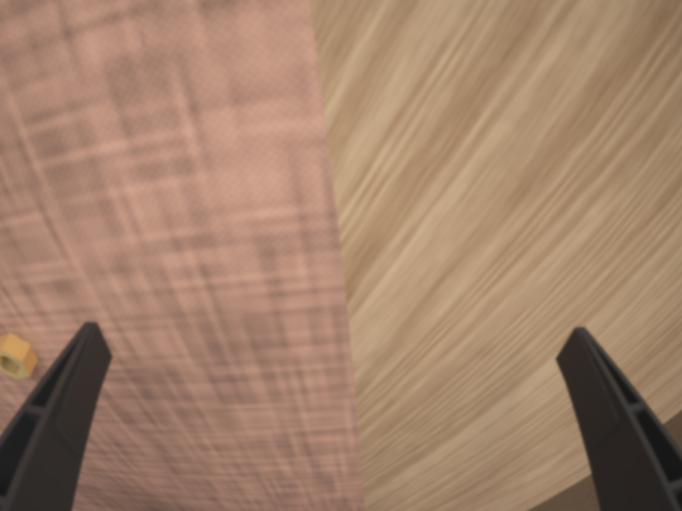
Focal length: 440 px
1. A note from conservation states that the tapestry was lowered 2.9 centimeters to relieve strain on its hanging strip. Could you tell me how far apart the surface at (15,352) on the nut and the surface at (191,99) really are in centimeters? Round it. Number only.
11
